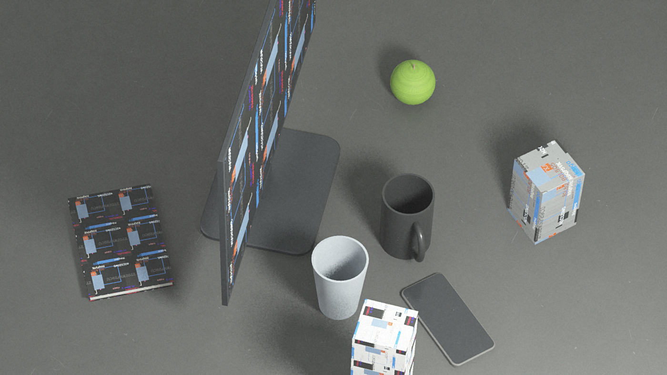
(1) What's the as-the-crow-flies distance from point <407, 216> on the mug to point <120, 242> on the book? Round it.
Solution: It comes to 0.4 meters.
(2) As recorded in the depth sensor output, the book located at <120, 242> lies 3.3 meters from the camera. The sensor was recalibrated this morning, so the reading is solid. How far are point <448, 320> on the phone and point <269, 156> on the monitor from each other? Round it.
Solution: 0.3 meters
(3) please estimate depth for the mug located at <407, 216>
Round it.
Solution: That's 3.2 meters.
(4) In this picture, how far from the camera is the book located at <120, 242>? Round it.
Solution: I'll go with the given 3.3 meters.
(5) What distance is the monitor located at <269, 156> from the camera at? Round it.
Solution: It's 3.3 meters away.
